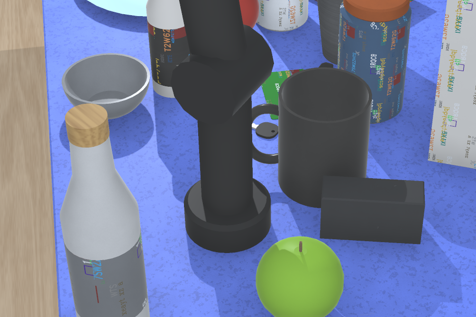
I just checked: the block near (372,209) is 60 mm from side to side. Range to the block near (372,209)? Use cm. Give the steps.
Physical size: about 6.0 cm (as stated)
Edge pixels: (370, 241), (374, 178)
Size in the image = sqrt((374 - 370)^2 + (241 - 178)^2) = 63 px
Focal length: about 1060 px
Distance from the camera = focal length * physical size / size in the image = 1060 * 6.0 / 63 = 101.0 cm
